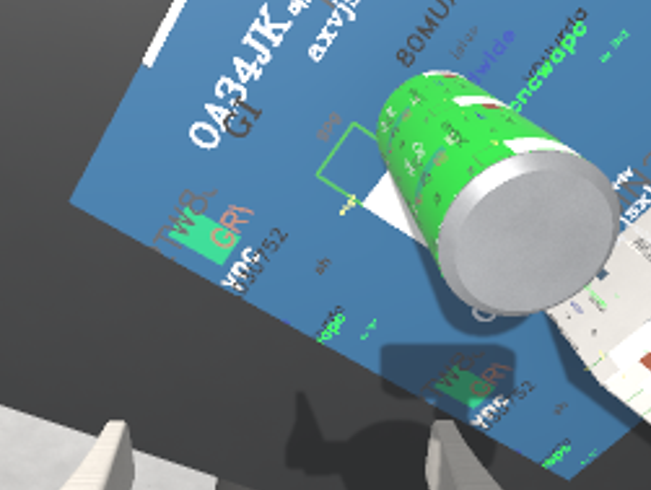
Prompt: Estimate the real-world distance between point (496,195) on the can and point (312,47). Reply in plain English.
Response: Between point (496,195) on the can and point (312,47), the distance is 0.143 m.

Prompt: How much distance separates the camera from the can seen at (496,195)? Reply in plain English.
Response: The depth of the can seen at (496,195) is 0.174 m.

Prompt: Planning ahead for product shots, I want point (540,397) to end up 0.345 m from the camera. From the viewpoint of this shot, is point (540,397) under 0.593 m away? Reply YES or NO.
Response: YES

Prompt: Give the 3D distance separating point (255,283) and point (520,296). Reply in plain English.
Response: The Euclidean distance from point (255,283) to point (520,296) measures 0.173 m.

